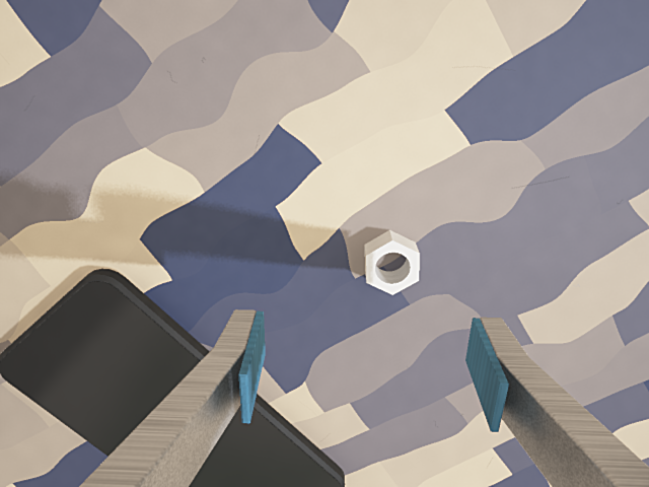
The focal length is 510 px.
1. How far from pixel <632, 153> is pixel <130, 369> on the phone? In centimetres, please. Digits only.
20.8
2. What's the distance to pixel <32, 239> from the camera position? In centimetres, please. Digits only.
19.5
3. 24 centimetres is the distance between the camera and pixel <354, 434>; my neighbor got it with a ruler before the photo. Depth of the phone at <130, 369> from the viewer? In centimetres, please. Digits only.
21.6
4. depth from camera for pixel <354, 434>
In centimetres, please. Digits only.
24
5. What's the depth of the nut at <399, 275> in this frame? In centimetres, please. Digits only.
20
